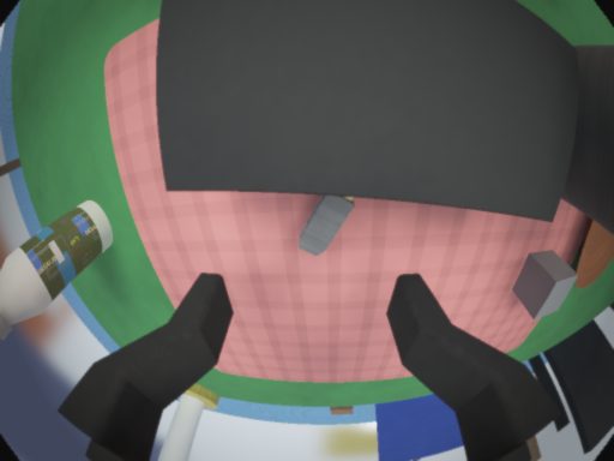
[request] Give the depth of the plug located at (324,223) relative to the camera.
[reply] 4.8 inches
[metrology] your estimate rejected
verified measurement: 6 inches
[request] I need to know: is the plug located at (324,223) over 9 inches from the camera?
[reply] nope
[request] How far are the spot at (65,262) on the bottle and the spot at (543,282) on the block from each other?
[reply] 18.1 inches
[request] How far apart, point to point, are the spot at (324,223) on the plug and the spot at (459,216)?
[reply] 4.3 inches
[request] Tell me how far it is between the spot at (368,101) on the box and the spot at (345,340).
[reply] 9.4 inches
